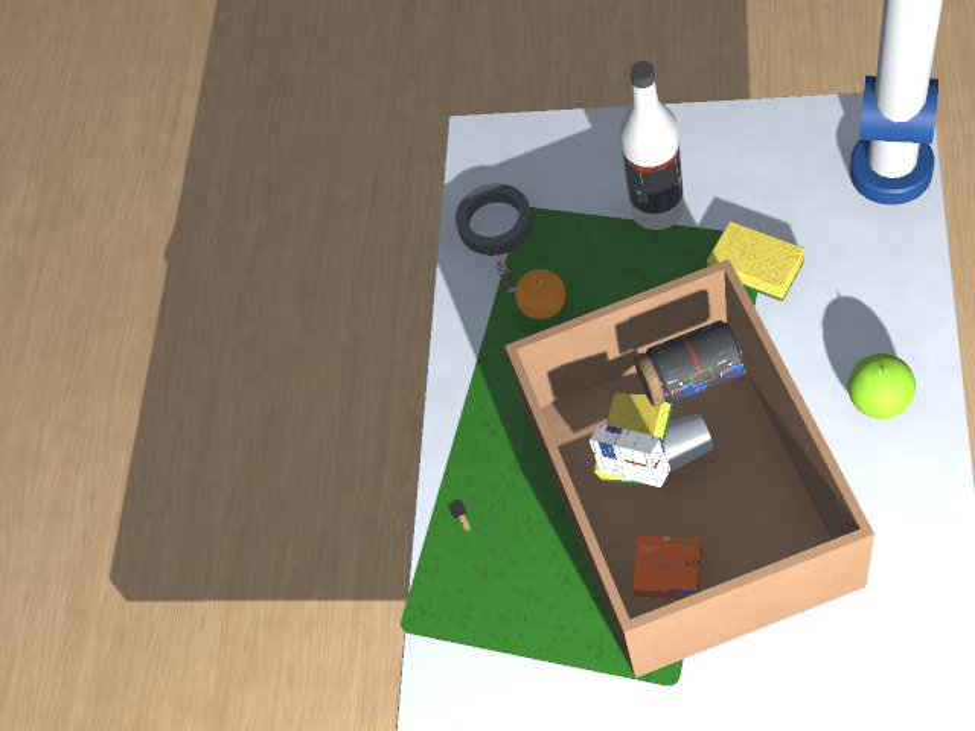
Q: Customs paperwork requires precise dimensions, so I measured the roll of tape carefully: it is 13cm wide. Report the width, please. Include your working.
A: Actual size: about 13.0 cm (from the question)
Answer: 13.0 cm
